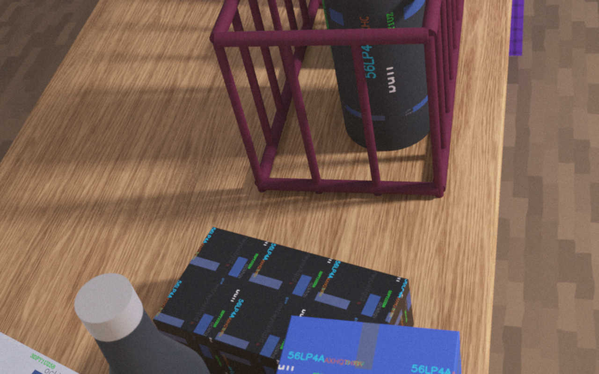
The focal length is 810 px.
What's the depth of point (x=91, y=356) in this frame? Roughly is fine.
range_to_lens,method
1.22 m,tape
1.22 m
